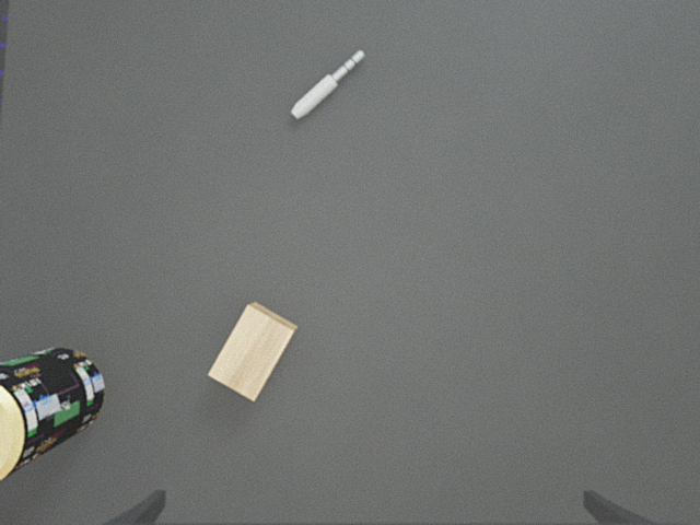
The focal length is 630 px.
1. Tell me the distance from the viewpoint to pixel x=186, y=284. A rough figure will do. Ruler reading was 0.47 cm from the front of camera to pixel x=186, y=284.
It looks closer to 0.47 m, so I'd double-check that 0.47 cm.
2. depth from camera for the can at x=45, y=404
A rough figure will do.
~0.38 m
